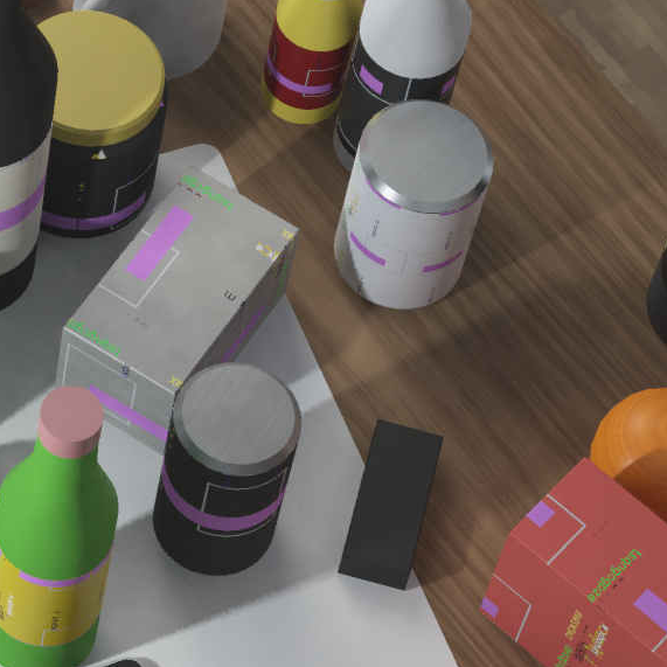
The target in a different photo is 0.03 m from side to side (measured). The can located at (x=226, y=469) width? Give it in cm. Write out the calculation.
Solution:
Depth ≈ 184.4 cm
Endpoints: (164, 453), (287, 484)
Apparent size = √((287 − 164)² + (484 − 453)²) = 127 px
Focal length ≈ 3590 px
True size = depth × apparent size ÷ focal length = 184.4 × 127 ÷ 3590 = 6.5 cm
